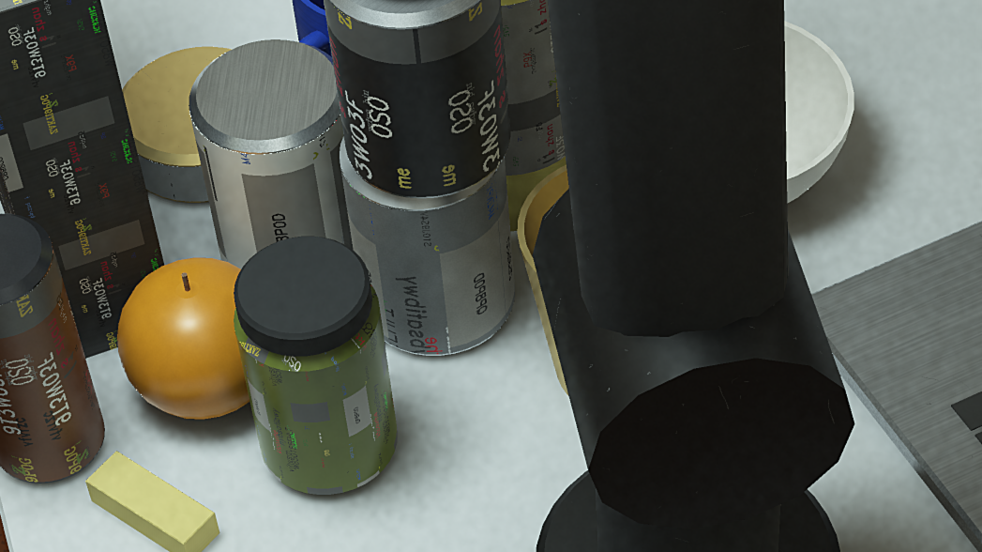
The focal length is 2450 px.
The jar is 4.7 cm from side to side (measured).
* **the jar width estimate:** 4.7 cm
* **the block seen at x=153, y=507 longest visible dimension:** 4.8 cm
